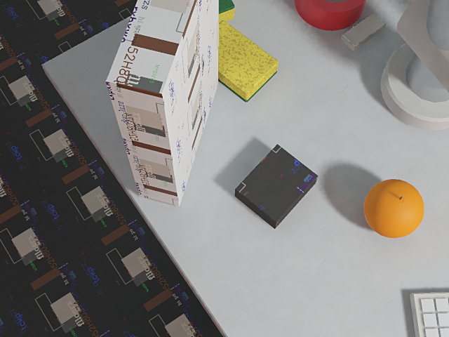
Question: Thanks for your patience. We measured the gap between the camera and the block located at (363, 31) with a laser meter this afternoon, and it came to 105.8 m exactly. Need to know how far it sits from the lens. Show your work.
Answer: 105.8 m can't be right, so I'll go by the picture.
Real span ≈ 6.8 cm
Edges: (346, 44), (380, 19)
Apparent span = sqrt((380 - 346)^2 + (44 - 19)^2) = 42 px
Focal length ≈ 690 px
Depth = focal length * real span / apparent span = 690 * 6.8 / 42 = 111.7 cm
